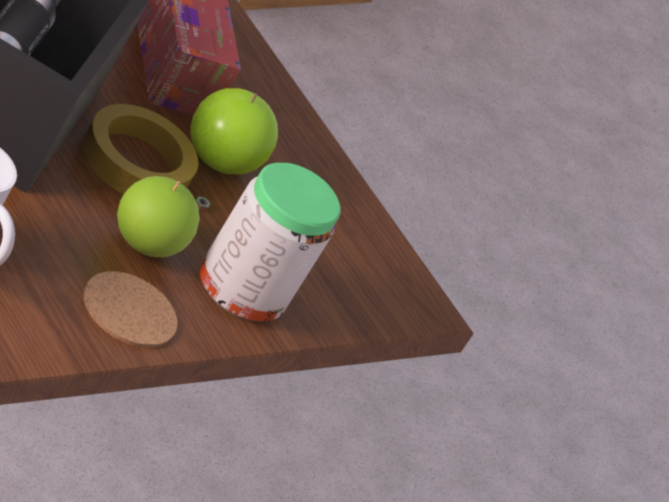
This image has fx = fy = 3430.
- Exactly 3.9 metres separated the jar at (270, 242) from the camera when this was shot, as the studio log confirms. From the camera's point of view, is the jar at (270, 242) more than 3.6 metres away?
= yes
